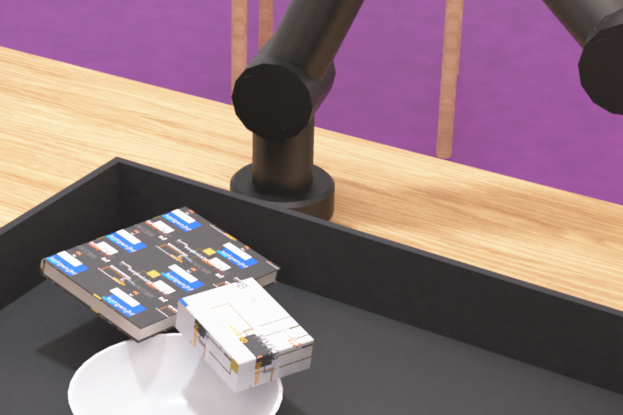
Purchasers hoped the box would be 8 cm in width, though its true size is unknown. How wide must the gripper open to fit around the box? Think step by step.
Distance from the camera ≈ 137.7 cm
Opposite edges: (206, 291), (283, 376)
Size in pixels = √((283 − 206)² + (376 − 291)²) = 115 px
Focal length ≈ 1760 px
Physical size = distance from the camera × size in pixels / focal length = 137.7 × 115 / 1760 = 9.0 cm
